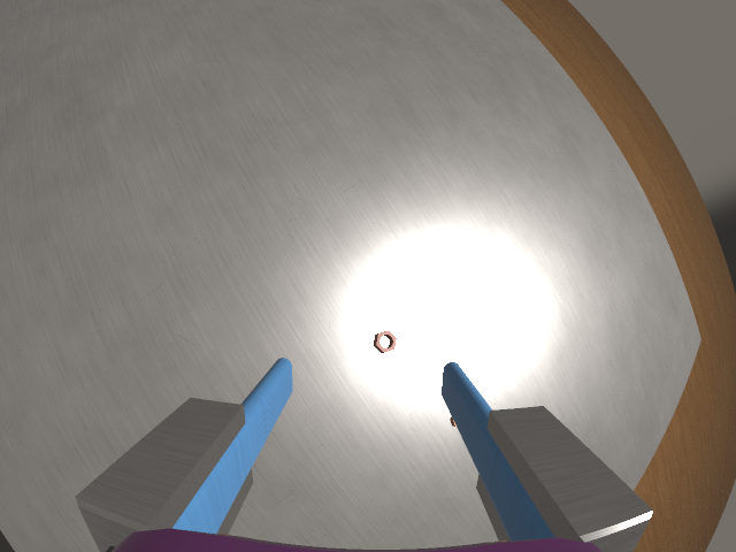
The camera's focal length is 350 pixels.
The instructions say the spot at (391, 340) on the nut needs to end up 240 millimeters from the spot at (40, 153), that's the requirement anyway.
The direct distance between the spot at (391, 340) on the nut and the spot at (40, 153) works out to 305 millimeters.
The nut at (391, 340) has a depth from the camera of 225 millimeters.
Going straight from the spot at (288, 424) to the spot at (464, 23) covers 473 millimeters.
